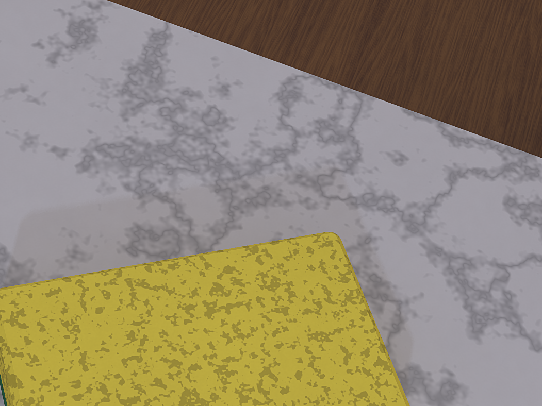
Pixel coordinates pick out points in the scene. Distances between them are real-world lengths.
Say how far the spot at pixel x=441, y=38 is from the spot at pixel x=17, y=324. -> 1.275m
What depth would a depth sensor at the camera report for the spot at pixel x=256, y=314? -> 0.378m
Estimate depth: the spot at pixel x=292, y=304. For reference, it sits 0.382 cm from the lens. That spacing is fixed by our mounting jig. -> Roughly 0.382m. The 0.382 cm figure must have the wrong number or unit.
